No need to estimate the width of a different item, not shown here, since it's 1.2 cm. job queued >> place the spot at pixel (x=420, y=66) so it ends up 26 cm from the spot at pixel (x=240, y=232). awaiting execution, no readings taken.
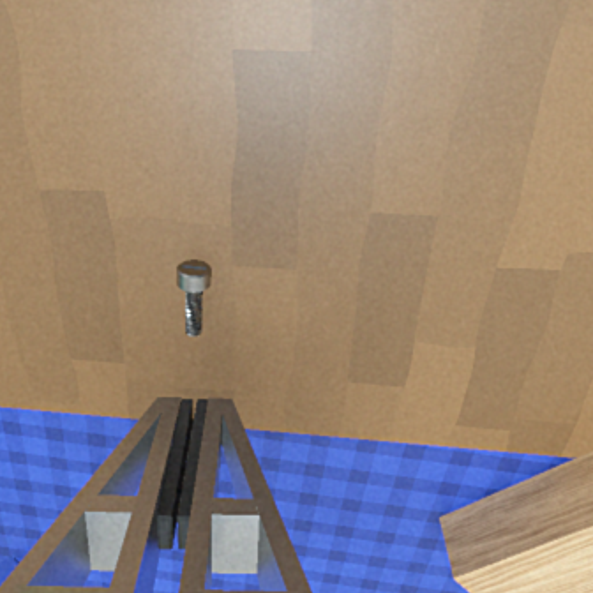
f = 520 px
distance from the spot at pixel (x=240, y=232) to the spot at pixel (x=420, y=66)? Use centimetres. Approx. 7.1 cm
